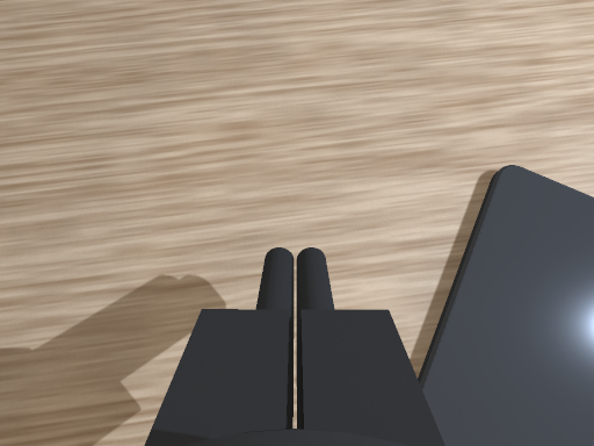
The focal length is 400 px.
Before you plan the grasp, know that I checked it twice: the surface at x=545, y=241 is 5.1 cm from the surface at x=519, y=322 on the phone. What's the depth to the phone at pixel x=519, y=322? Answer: The camera is 21.7 cm from the phone at pixel x=519, y=322.
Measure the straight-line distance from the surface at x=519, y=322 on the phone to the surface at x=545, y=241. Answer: The answer is 5.1 cm.
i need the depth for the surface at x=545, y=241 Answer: Depth: 23.1 cm.
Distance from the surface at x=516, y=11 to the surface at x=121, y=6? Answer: 29 cm
